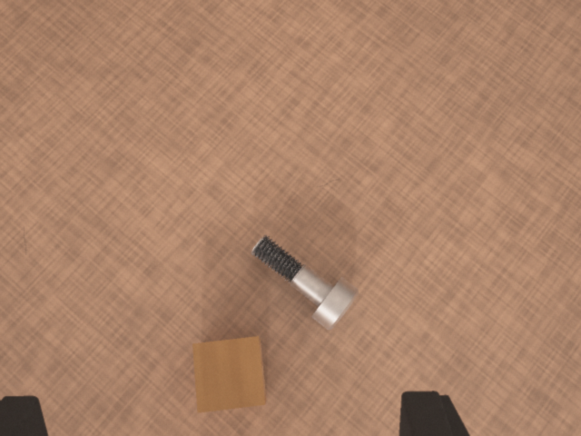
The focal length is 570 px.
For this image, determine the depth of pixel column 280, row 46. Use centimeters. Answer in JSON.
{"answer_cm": 25.1}
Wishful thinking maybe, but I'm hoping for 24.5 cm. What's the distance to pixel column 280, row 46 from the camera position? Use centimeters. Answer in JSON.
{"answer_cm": 25.1}
